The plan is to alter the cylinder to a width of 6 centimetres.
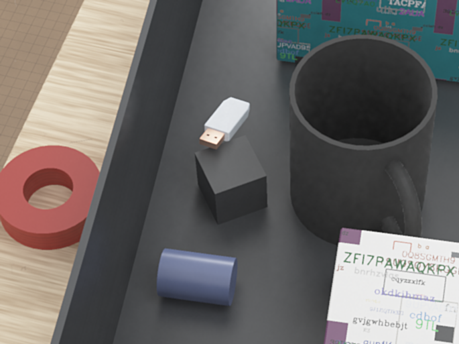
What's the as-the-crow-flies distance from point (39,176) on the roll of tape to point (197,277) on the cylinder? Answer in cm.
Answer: 13.8 cm
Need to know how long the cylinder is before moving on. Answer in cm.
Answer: 4.7 cm
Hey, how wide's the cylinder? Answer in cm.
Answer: 2.8 cm
